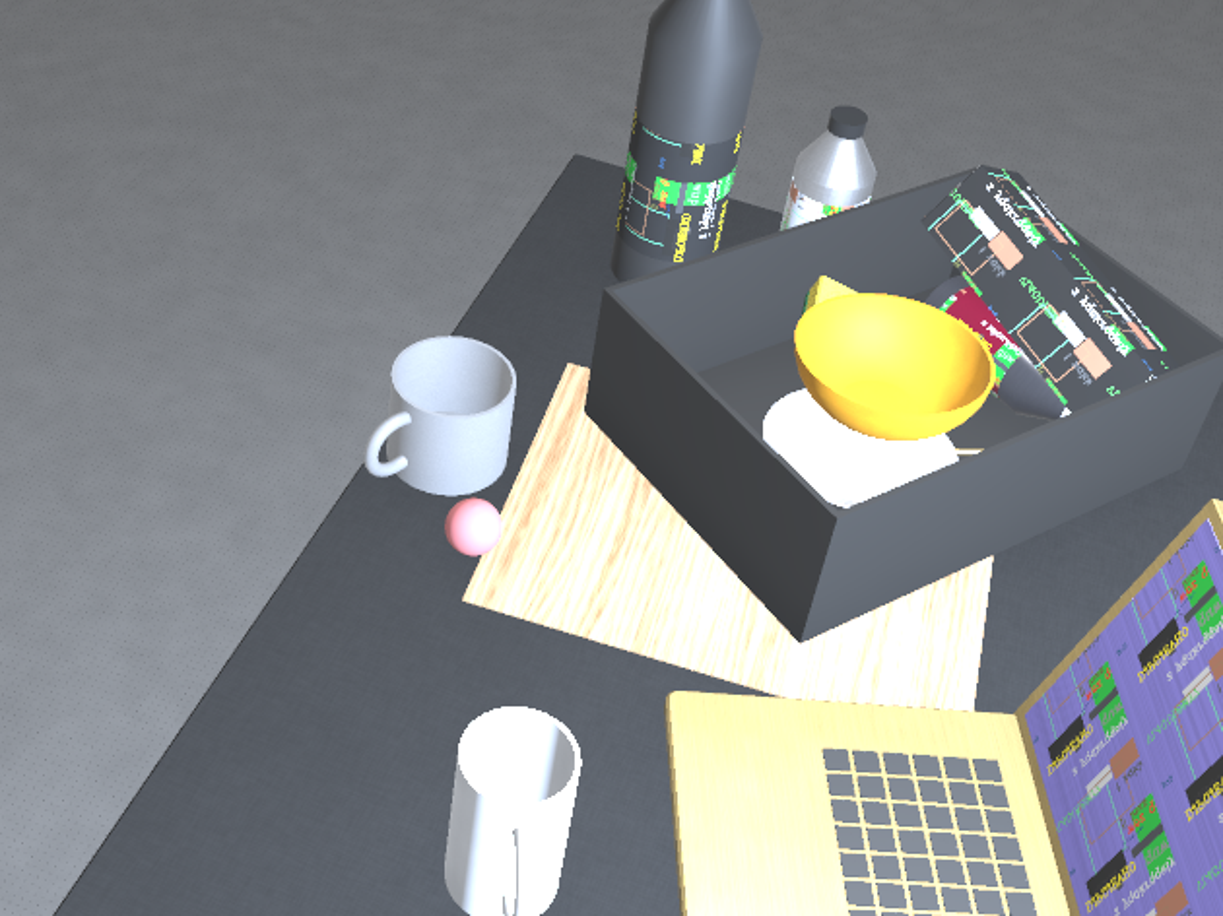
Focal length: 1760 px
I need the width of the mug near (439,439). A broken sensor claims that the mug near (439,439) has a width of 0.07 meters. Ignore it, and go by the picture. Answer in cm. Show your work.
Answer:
Depth ~ 125.0 cm
Edge pixels: (390, 396), (510, 435)
Size in pixels = sqrt((510 - 390)**2 + (435 - 396)**2) = 126 px
Physical size = depth * size in pixels / focal length = 125.0 * 126 / 1760 = 8.9 cm
